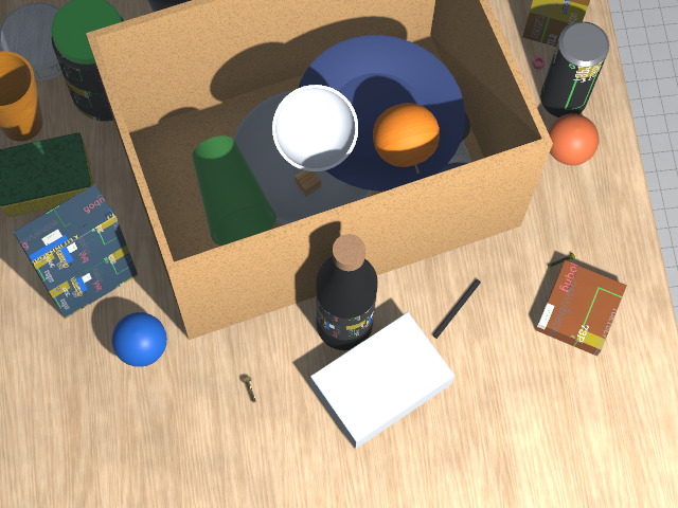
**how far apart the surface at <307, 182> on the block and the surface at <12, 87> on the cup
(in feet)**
1.1 ft

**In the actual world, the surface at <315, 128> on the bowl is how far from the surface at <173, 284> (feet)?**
0.7 ft

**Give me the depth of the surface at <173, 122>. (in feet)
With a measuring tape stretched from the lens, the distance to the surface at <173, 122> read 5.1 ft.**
5.1 ft

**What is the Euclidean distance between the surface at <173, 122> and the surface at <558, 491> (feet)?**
1.9 ft

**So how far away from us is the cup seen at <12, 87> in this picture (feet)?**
5 ft

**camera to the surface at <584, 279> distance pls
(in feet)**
4.8 ft

